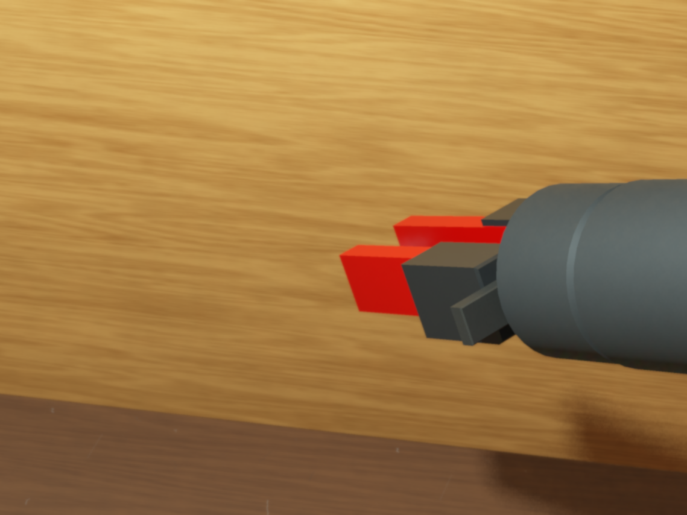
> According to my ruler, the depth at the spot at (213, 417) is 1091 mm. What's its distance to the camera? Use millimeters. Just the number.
1091
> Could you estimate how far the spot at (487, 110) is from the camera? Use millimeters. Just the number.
894
